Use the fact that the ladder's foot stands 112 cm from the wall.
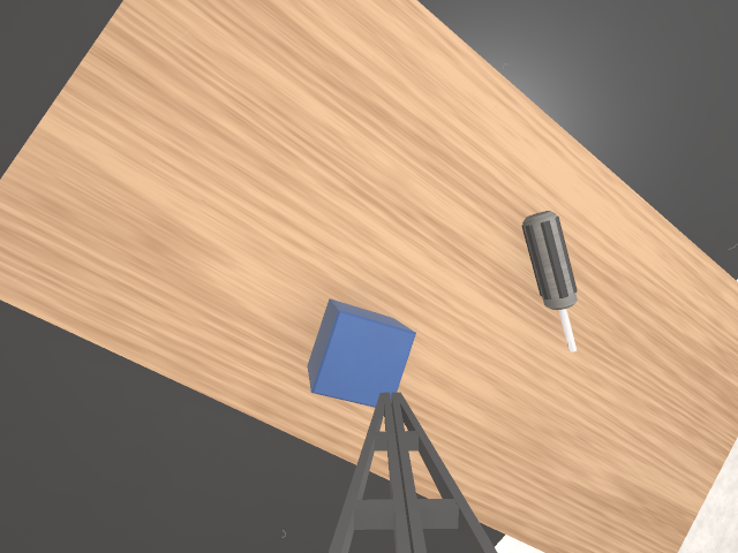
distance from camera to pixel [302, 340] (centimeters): 23
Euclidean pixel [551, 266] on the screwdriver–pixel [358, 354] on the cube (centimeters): 16
